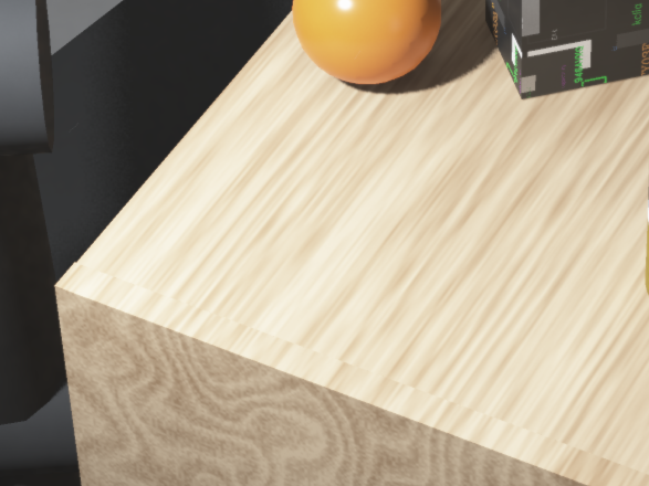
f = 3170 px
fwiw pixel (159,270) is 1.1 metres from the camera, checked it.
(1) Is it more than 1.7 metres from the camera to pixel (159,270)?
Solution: No.
